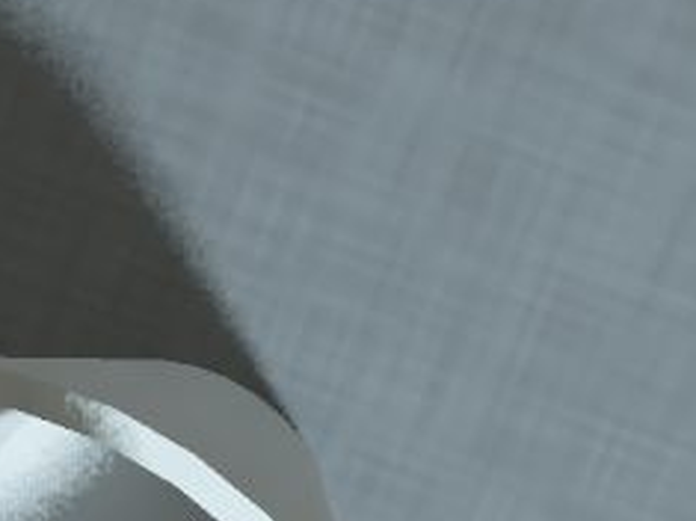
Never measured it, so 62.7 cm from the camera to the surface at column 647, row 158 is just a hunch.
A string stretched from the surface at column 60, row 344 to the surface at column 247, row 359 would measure 3 cm.
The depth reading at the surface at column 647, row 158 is 18.2 cm.
